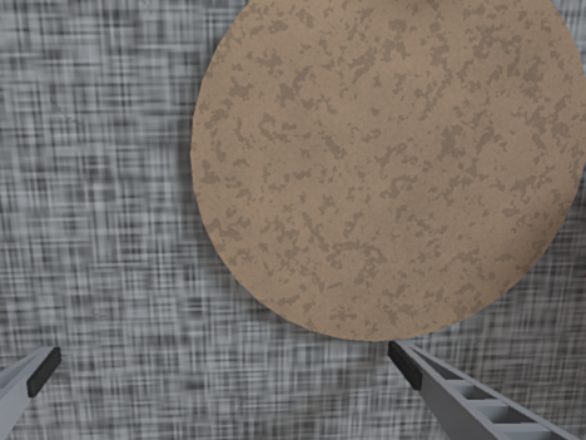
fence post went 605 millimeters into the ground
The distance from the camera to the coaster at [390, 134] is 103 millimeters.
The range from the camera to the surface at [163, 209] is 99 millimeters.
